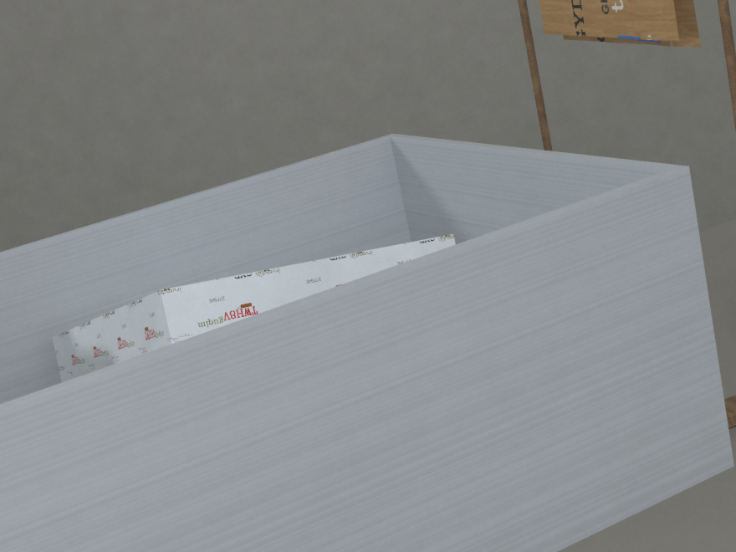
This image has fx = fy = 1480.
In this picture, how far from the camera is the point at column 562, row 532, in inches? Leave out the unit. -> 38.3
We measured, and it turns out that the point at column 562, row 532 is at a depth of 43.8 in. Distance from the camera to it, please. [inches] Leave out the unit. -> 43.8
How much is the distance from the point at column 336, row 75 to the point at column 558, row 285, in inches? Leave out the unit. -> 151.4
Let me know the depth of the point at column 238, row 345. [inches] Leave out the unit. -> 37.9
